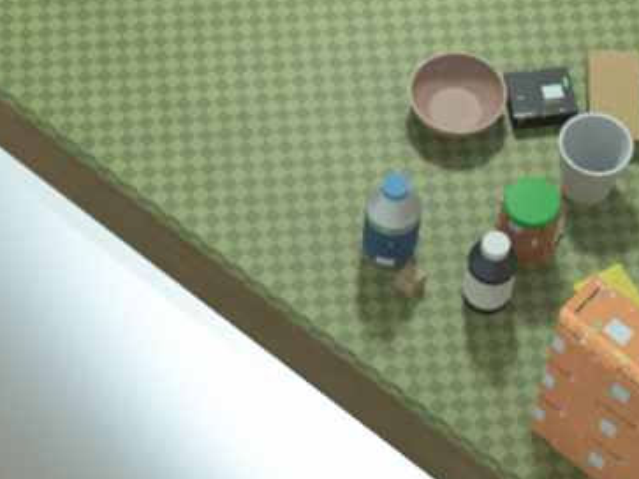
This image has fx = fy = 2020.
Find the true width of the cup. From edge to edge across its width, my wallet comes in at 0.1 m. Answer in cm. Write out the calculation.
Distance from the camera ≈ 240.2 cm
Edges: (560, 158), (629, 158)
Apparent size = 629 - 560 = 69 px
Real size = distance from the camera · apparent size / focal length = 240.2 · 69 / 2020 = 8.2 cm
